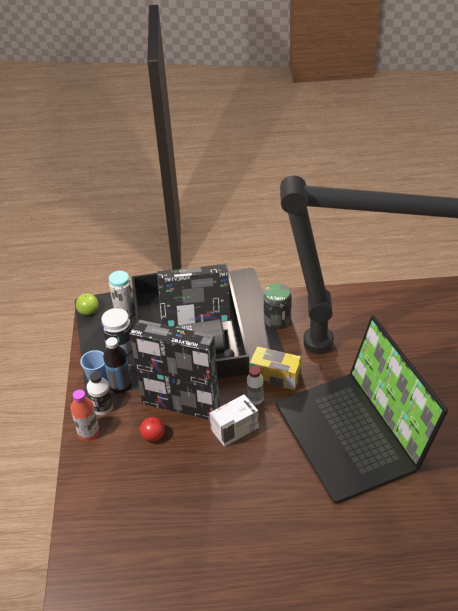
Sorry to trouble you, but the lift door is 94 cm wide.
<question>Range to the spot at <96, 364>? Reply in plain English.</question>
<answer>The spot at <96, 364> sits 241 cm from the camera.</answer>
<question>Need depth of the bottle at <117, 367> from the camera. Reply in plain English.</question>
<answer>The distance from the camera to the bottle at <117, 367> is 230 cm.</answer>
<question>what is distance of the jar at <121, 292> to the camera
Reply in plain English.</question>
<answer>Relative to the camera, the jar at <121, 292> sits at a depth of 251 cm.</answer>
